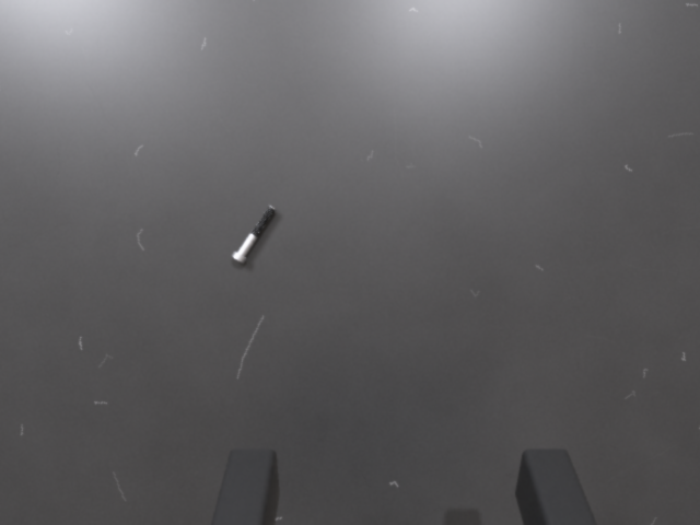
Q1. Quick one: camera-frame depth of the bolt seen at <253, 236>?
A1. 19.3 cm

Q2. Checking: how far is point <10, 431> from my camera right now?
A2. 19.7 cm

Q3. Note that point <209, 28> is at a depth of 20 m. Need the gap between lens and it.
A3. 20 m can't be right. It looks like about 19.8 cm.

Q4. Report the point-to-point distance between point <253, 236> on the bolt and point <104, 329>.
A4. 5.7 cm

